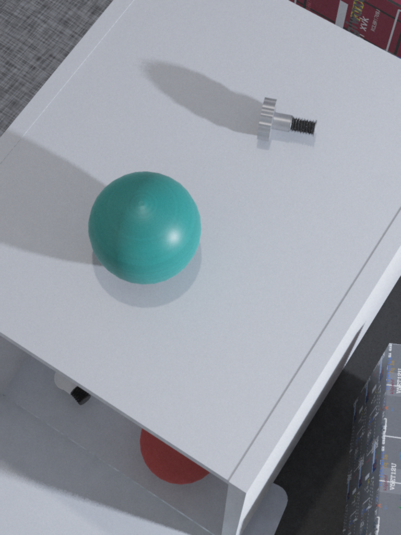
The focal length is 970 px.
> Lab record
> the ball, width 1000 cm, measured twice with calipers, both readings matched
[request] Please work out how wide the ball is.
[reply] That 1000 cm doesn't fit this picture. I'd estimate 6.8 cm.
